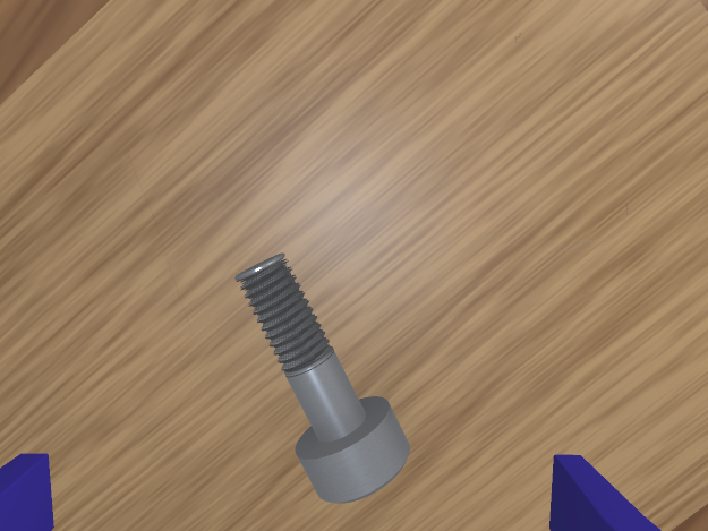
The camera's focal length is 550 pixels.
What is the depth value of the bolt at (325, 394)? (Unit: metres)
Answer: 0.151 m
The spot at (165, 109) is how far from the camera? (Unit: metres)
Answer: 0.162 m
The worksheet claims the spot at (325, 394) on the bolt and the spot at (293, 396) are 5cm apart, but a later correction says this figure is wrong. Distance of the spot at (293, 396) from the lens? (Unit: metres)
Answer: 0.175 m
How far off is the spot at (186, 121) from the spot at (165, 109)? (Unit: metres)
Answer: 0.007 m
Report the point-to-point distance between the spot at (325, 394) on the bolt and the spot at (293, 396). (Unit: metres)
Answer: 0.027 m
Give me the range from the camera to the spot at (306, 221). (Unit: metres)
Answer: 0.167 m
